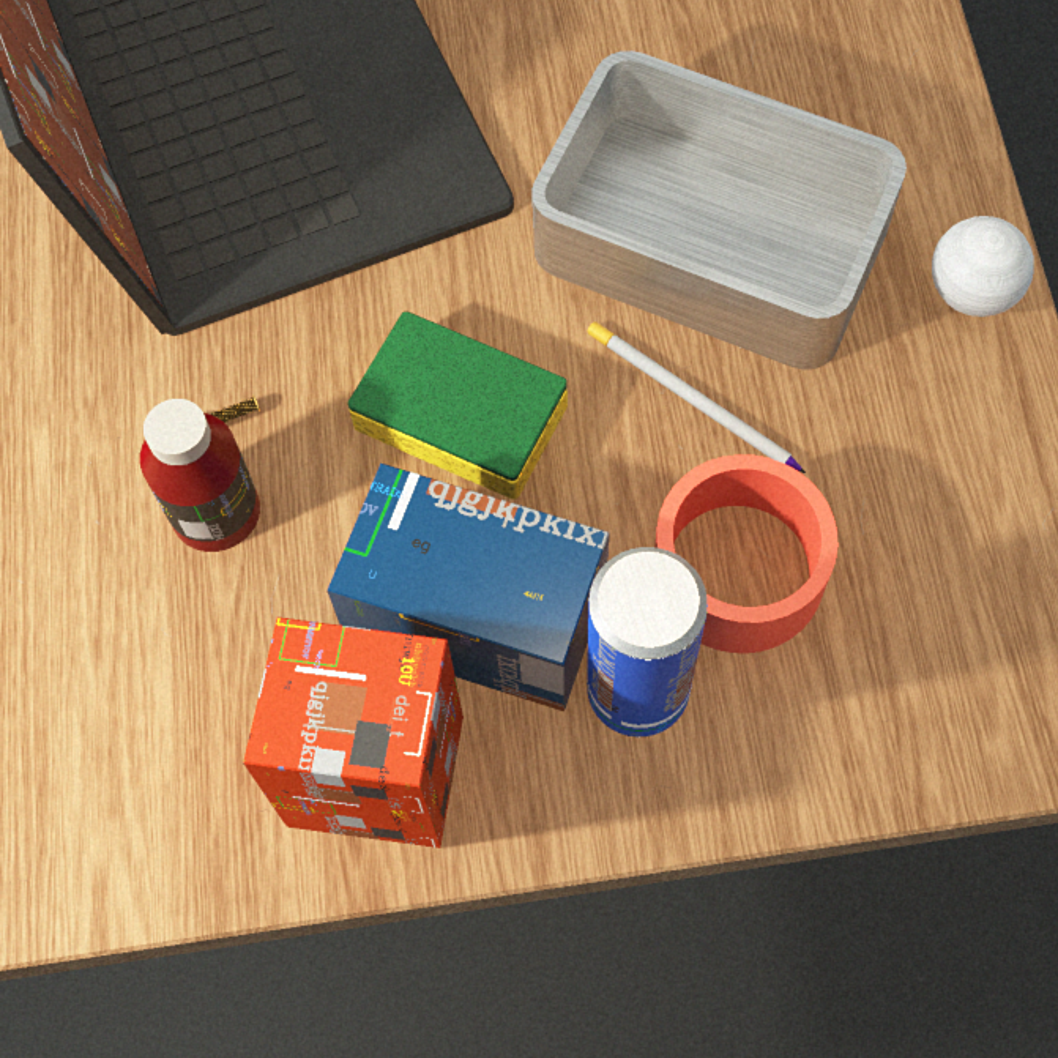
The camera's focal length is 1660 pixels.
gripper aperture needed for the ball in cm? 5.5 centimetres
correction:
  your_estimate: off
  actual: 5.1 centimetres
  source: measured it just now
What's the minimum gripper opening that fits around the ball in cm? 5.1 centimetres
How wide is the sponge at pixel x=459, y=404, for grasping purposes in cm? 6.6 centimetres
